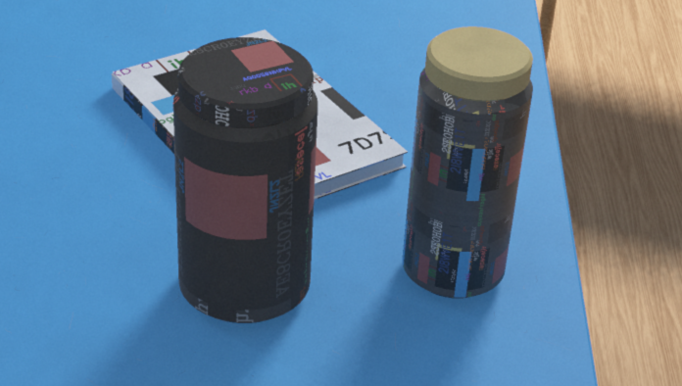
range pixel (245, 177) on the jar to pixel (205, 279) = 77mm
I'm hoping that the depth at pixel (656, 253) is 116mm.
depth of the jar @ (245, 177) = 690mm
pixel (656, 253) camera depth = 2318mm
